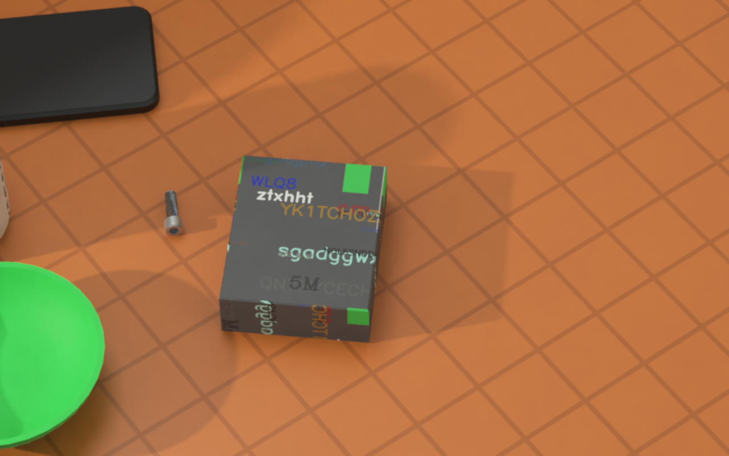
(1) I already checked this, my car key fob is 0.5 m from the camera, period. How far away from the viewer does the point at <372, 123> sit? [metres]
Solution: 1.32 m
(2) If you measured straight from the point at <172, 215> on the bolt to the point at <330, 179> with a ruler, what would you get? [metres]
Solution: 0.08 m
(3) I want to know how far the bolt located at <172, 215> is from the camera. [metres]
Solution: 1.28 m
